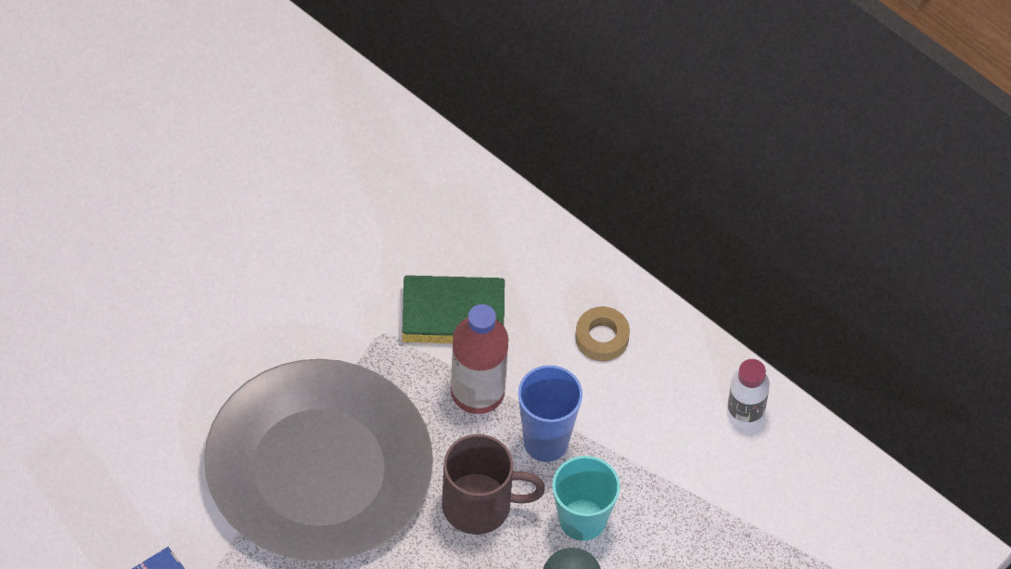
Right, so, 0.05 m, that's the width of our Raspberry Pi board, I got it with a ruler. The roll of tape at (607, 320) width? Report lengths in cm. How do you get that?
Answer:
Depth ≈ 546.0 cm
Opposite edges: (576, 333), (629, 333)
Span in the image = 629 - 576 = 53 px
Focal length ≈ 4840 px
Actual span = depth · span in the image / focal length = 546.0 · 53 / 4840 = 6.0 cm
